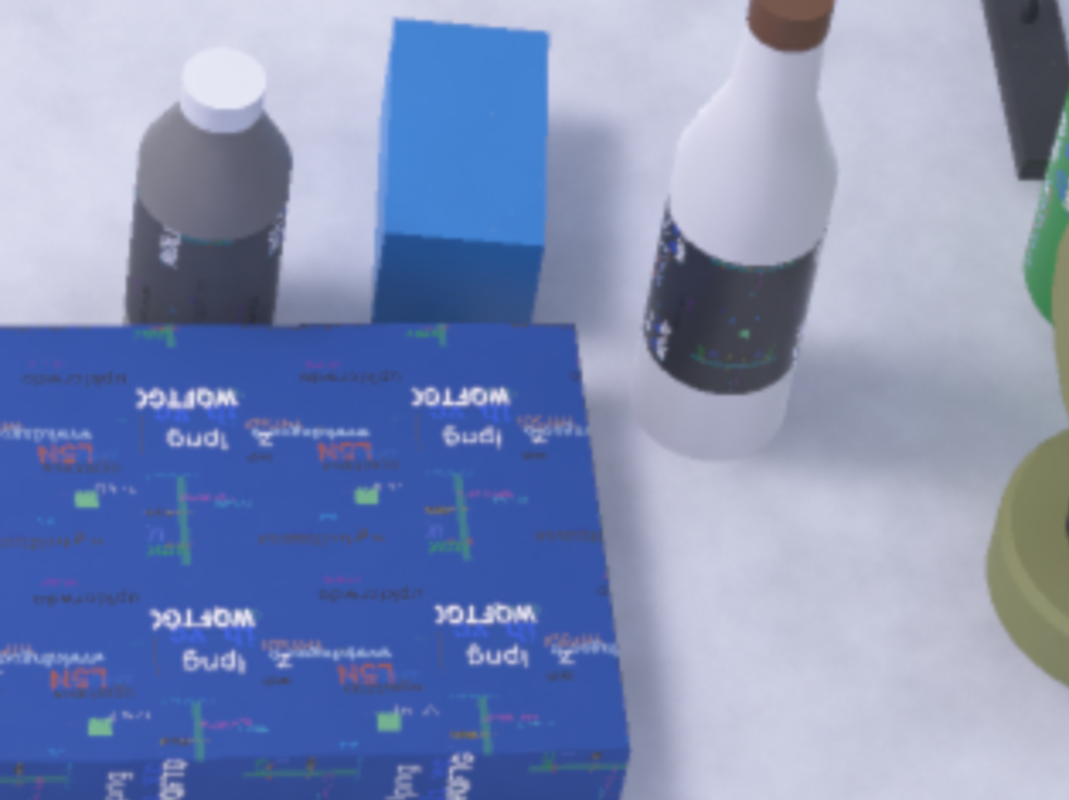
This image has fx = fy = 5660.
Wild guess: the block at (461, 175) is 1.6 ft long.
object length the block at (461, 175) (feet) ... 0.4
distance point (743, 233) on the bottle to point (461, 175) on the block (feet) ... 0.5
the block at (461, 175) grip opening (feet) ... 0.2
